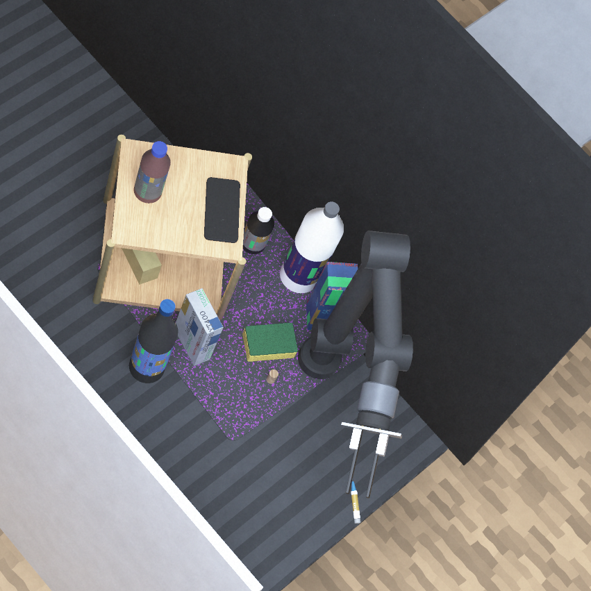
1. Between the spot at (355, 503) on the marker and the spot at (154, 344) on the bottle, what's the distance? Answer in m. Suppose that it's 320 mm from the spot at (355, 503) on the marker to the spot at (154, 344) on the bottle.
0.32
